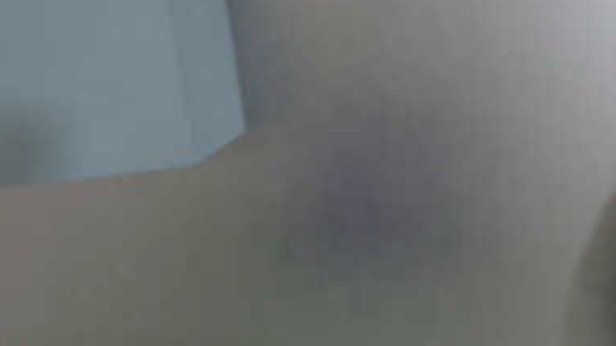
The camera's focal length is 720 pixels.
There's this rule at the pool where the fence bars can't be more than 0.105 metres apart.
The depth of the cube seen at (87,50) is 0.133 metres.
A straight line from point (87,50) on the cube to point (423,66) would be 0.08 metres long.
